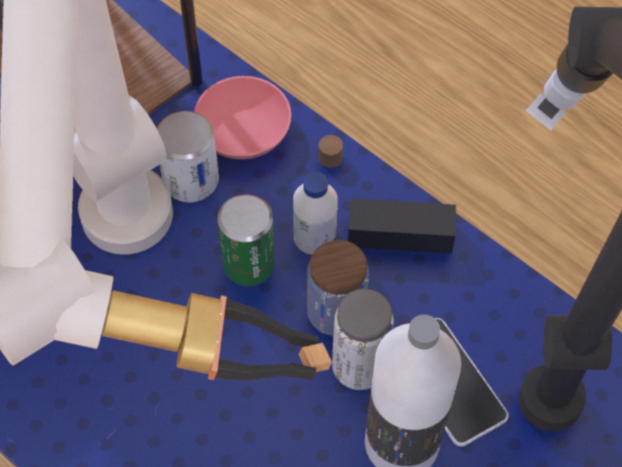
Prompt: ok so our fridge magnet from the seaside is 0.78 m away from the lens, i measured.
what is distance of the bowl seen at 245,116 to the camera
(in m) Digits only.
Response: 1.71

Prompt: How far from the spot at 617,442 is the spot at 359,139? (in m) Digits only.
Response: 1.44

